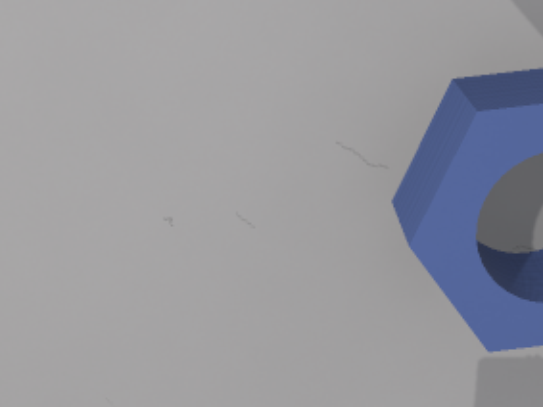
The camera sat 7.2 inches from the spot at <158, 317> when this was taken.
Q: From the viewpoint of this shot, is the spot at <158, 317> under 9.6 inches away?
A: yes
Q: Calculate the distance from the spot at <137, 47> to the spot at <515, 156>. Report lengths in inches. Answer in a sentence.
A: I get 2.3 inches.
